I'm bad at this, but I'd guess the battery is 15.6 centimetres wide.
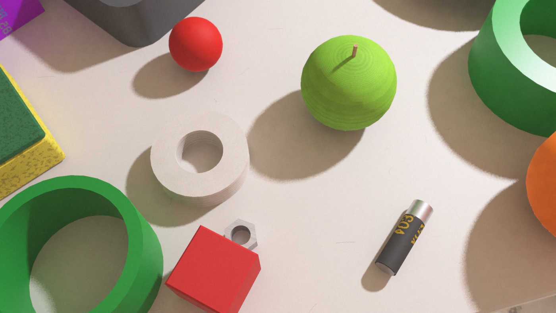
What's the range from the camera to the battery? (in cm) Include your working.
True size ~ 1.4 cm
Edges: (394, 231), (414, 243)
Apparent size = sqrt((414 - 394)**2 + (243 - 231)**2) = 23 px
Focal length ~ 480 px
Depth = focal length * true size / apparent size = 480 * 1.4 / 23 = 29.2 cm
